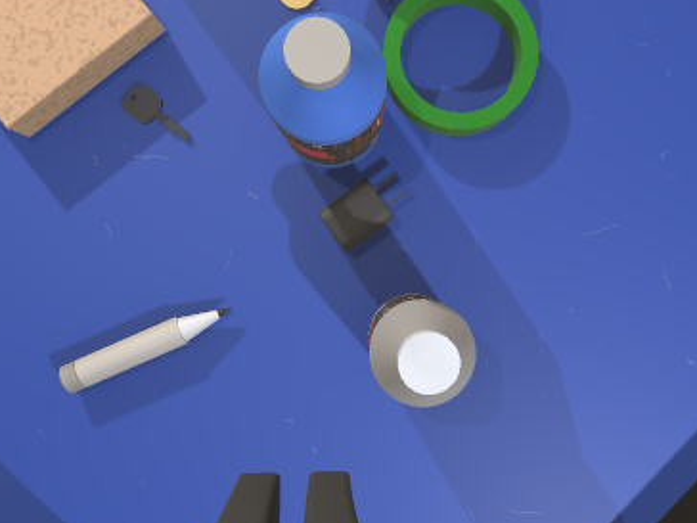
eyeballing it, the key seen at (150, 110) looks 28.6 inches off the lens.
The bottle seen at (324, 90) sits 14.1 inches from the camera.
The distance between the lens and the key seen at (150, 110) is 19.4 inches.
